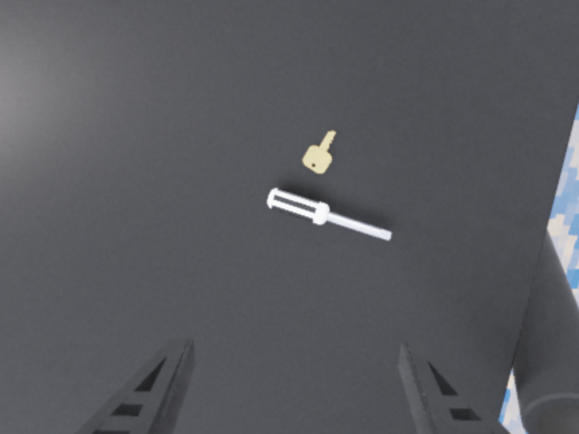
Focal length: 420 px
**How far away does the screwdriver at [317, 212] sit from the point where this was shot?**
It's about 38.8 centimeters away.

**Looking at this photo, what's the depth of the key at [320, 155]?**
It's 37.6 centimeters away.

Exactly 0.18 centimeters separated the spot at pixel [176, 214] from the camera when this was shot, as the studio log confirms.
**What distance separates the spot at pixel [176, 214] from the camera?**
It looks closer to 46.8 centimeters, so I'd double-check that 0.18 centimeters.

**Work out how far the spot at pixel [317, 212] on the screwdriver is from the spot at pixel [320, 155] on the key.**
Approximately 5.3 centimeters.

